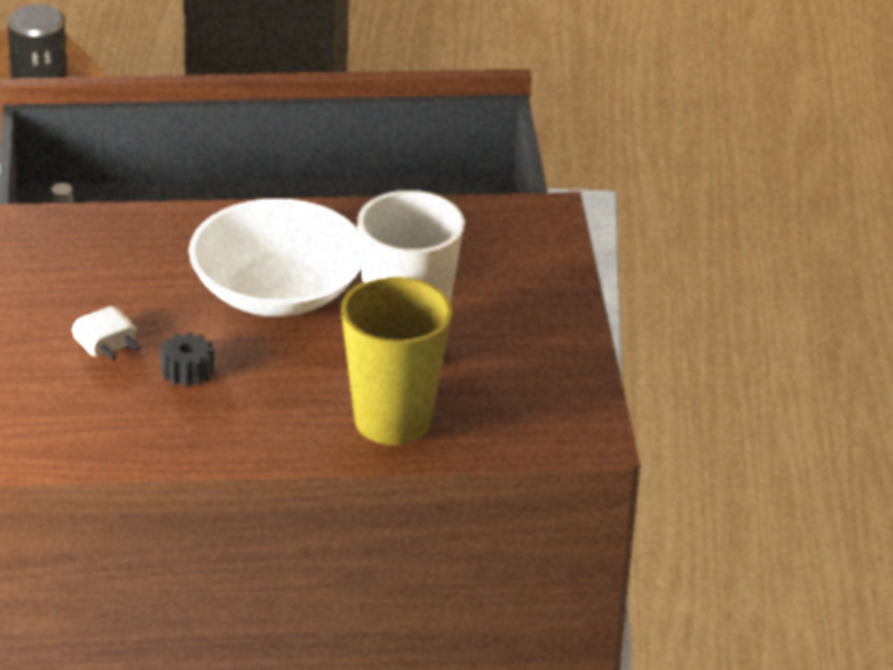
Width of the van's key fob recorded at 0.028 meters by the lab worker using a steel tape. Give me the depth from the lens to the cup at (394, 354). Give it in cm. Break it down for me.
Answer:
Real size ≈ 6.0 cm
Edge pixels: (349, 360), (441, 360)
Size in the image = 441 - 349 = 92 px
Focal length ≈ 2960 px
Depth = focal length · real size / size in the image = 2960 · 6.0 / 92 = 193.0 cm
